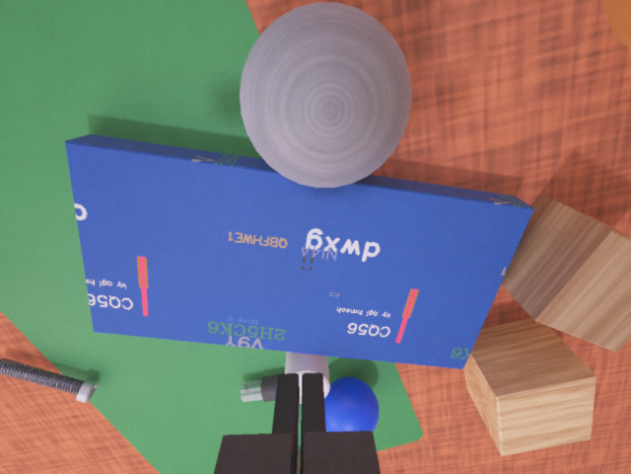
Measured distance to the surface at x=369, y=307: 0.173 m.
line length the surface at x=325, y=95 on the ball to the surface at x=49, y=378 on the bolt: 0.227 m
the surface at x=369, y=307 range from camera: 0.173 m
